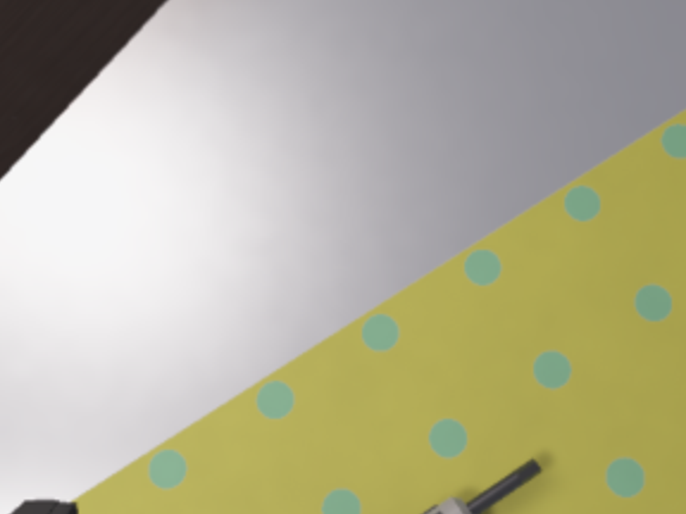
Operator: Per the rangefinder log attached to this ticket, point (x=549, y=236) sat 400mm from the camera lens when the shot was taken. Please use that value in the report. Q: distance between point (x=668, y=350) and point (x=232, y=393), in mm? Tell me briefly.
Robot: In the real scene, point (x=668, y=350) and point (x=232, y=393) are separated by 195mm, point to point.
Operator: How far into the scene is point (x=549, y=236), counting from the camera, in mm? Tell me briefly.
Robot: The distance from the camera to point (x=549, y=236) is 400mm.
